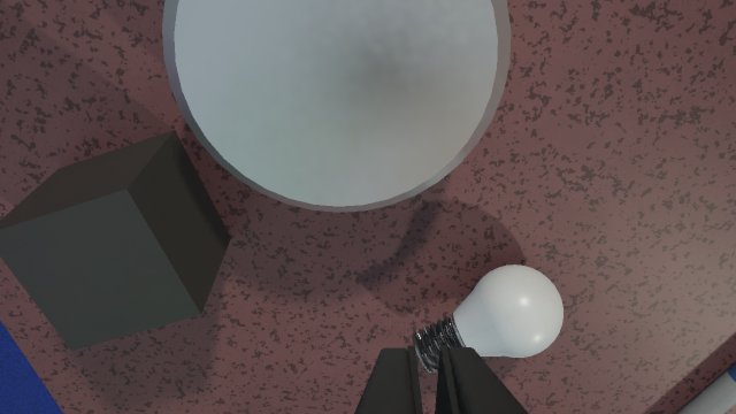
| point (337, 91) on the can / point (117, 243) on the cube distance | 7.1 centimetres. |
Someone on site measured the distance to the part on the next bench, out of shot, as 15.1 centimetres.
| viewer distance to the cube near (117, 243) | 15.3 centimetres. |
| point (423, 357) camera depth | 20 centimetres. |
